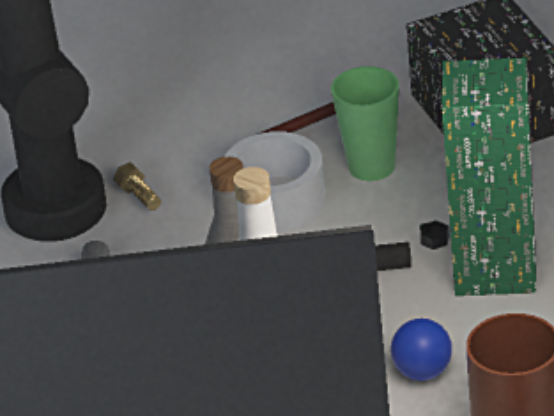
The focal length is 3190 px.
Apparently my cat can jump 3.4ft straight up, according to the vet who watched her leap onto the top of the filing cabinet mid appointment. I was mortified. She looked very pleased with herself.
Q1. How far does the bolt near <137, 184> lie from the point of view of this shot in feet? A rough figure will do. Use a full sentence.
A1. The camera sees the bolt near <137, 184> at a depth of 10ft.

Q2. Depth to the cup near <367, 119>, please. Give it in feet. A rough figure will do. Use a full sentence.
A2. The distance between the lens and the cup near <367, 119> is 10ft.

